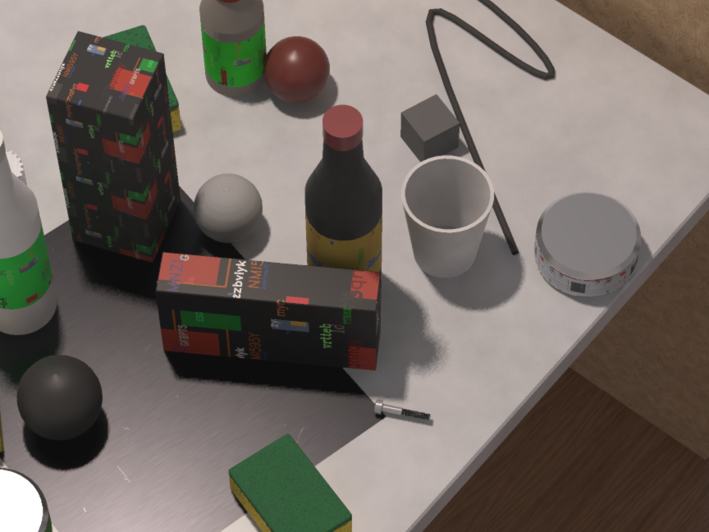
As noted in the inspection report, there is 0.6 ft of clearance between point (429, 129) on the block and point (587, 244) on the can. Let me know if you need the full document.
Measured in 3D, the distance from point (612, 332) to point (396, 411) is 2.4 ft.
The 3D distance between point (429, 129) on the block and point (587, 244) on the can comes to 0.6 ft.
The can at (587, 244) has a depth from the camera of 7 ft.
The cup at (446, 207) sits 7.1 ft from the camera.
